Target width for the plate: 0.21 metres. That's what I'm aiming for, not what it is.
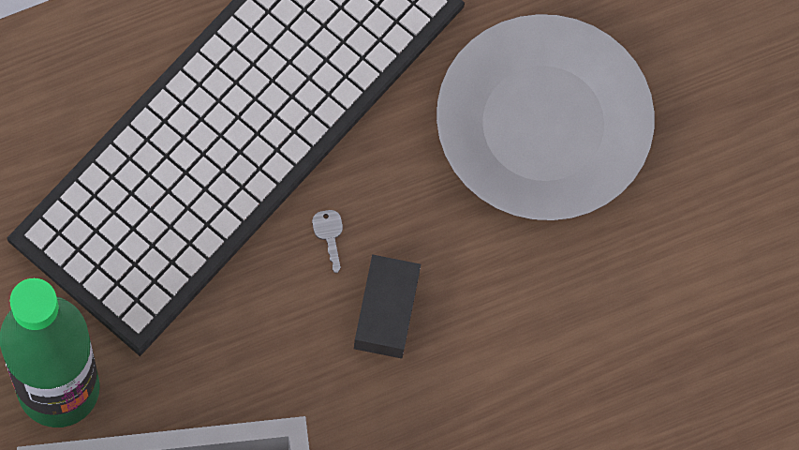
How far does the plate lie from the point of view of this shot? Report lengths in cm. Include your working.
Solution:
Actual size: about 15.7 cm
Endpoints: (438, 111), (653, 123)
Size in pixels = sqrt((653 - 438)^2 + (123 - 111)^2) = 215 px
Focal length: about 2890 px
Distance = focal length * actual size / size in pixels = 2890 * 15.7 / 215 = 211.0 cm
